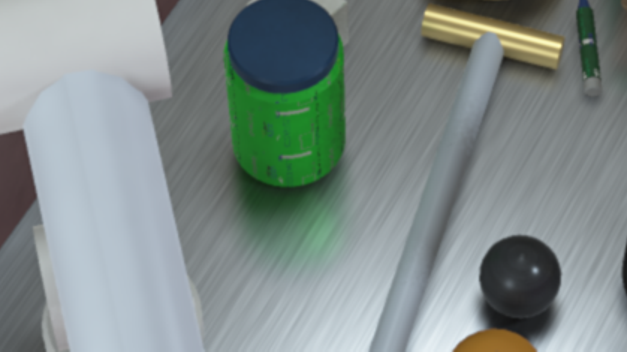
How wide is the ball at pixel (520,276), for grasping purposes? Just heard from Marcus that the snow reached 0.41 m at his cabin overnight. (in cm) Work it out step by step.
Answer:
Distance from the camera: about 157.7 cm
Endpoints: (479, 276), (560, 276)
Size in pixels = 560 - 479 = 81 px
Focal length: about 2210 px
Real size = distance from the camera * size in pixels / focal length = 157.7 * 81 / 2210 = 5.8 cm
